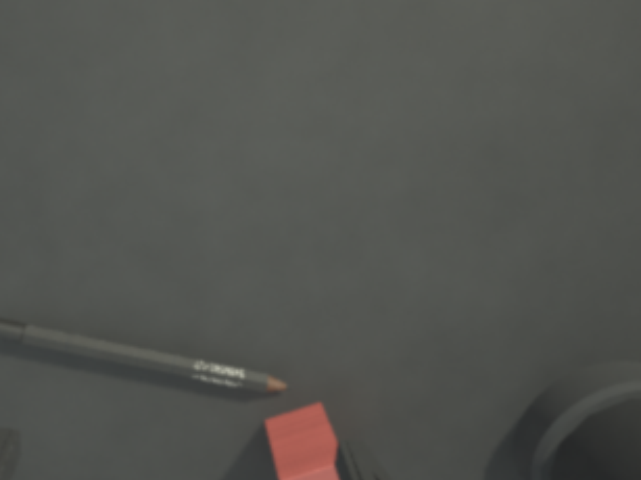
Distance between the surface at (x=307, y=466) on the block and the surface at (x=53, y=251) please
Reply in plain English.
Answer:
roughly 15 cm
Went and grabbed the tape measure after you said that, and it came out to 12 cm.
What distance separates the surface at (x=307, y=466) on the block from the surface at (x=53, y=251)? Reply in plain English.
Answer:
I'll go with the given 12 cm.
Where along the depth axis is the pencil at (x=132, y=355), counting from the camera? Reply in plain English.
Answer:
The camera is 19.7 cm from the pencil at (x=132, y=355).
